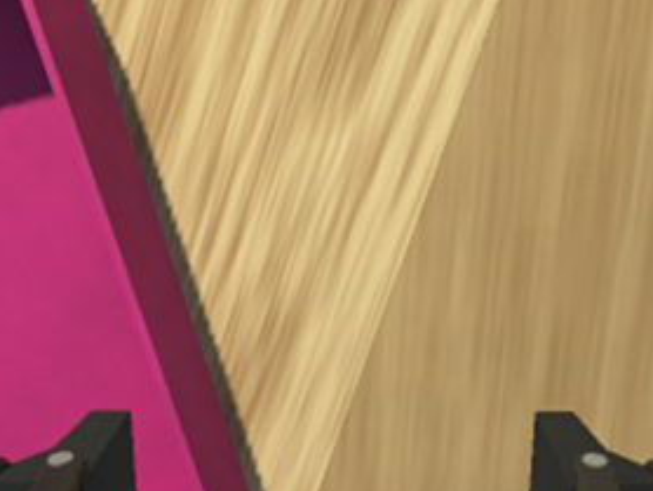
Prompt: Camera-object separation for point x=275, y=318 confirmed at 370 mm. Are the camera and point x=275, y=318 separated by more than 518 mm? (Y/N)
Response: N.

